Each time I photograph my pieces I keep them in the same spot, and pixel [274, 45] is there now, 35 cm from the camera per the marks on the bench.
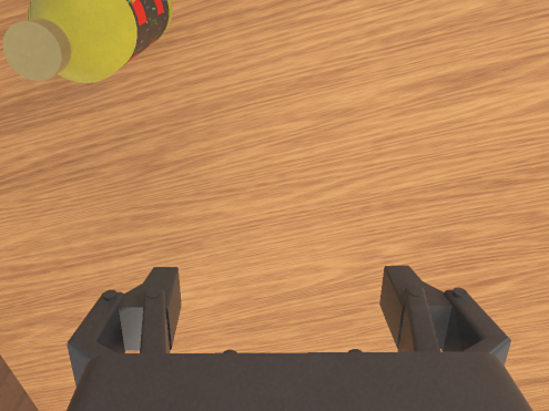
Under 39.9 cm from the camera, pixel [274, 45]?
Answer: yes
